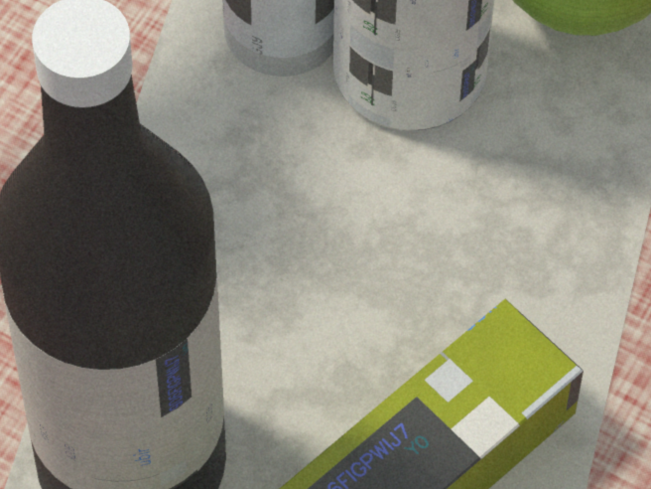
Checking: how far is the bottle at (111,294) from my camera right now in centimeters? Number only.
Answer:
94.9
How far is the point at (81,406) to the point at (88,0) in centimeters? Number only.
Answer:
18.9
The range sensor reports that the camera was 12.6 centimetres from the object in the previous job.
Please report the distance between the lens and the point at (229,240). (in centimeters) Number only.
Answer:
118.4
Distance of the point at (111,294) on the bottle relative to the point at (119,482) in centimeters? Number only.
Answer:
13.9
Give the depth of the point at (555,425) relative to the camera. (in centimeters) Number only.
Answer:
113.6
